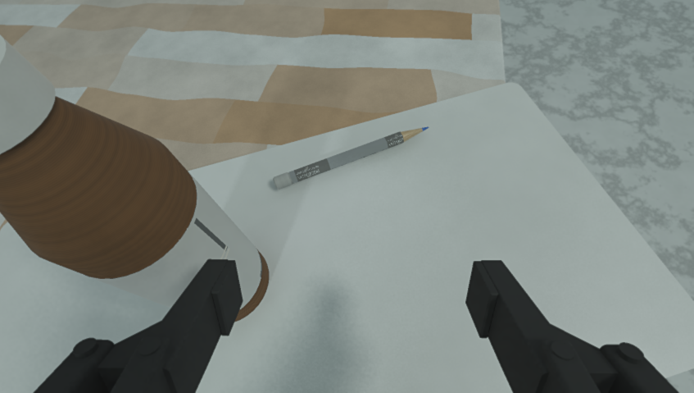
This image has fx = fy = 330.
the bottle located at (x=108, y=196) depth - 9.6cm
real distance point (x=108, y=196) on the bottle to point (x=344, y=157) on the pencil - 16.3cm
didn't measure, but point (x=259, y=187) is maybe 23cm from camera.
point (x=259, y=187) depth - 24.6cm
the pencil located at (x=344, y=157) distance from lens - 24.2cm
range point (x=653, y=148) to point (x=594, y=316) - 141.3cm
